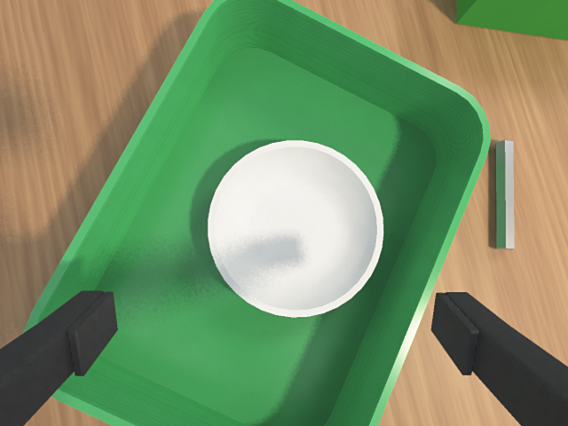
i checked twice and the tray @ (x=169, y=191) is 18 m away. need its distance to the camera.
It looks closer to 17.9 cm, so I'd double-check that 18 m.
